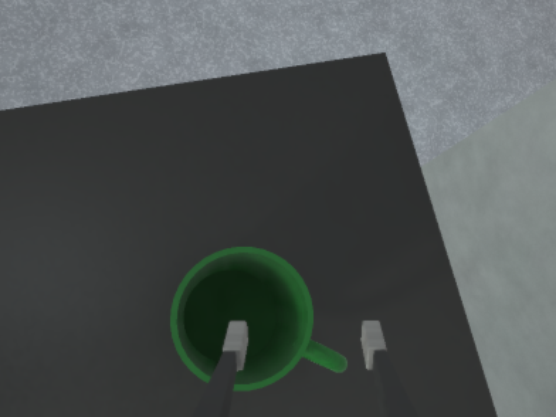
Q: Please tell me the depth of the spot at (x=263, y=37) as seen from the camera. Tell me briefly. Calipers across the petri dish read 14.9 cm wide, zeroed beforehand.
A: Roughly 137.7 cm from the viewpoint.
